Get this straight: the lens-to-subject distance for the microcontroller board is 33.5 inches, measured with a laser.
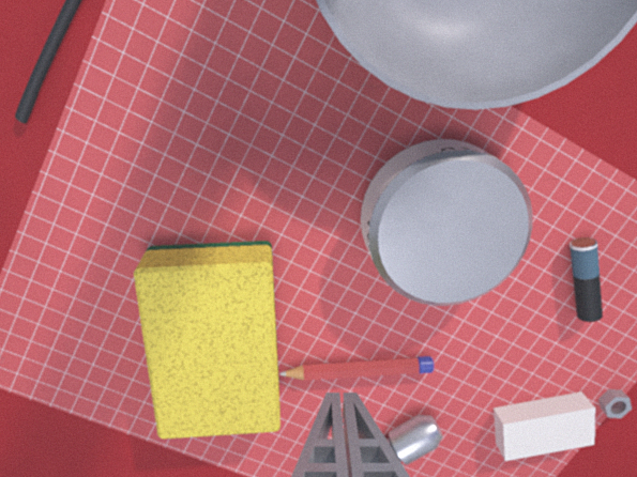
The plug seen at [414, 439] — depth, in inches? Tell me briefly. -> Approximately 13.5 inches.
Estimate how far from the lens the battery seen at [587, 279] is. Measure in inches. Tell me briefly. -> Somewhere near 12.5 inches.
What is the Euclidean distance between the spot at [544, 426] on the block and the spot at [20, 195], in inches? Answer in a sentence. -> That's roughly 13.3 inches.
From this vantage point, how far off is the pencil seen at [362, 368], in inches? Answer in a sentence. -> I'd estimate 13.1 inches.
